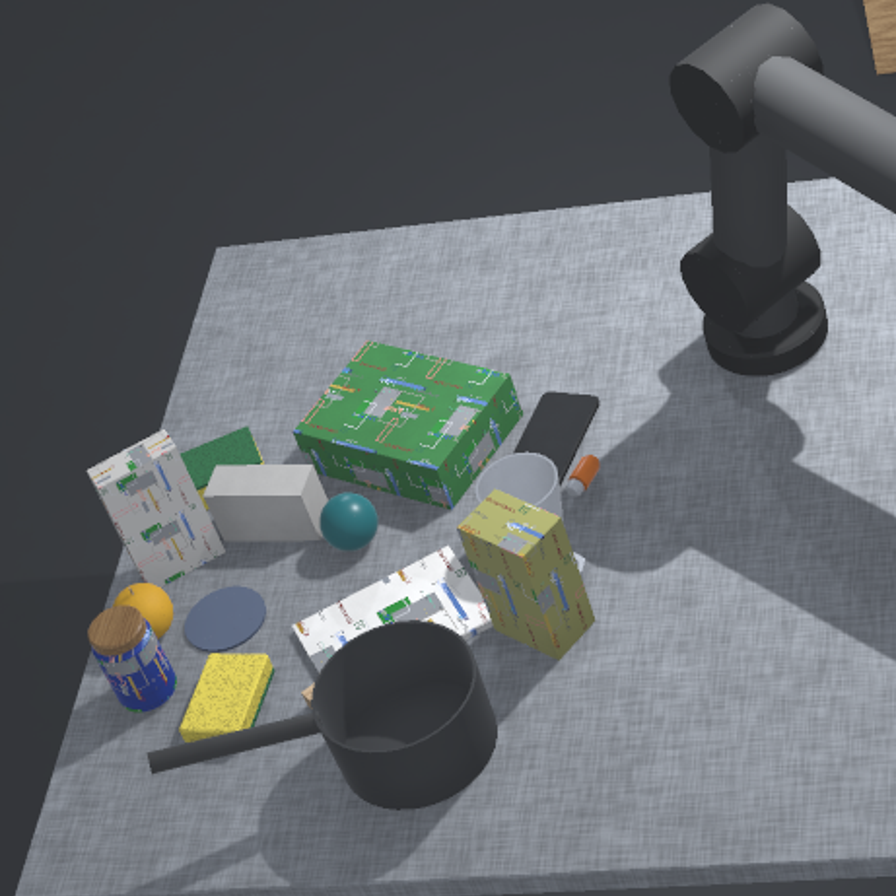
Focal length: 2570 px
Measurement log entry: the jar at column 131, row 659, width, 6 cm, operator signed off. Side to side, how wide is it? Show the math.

Real span = 6.0 cm (your figure)
Answer: 6.0 cm
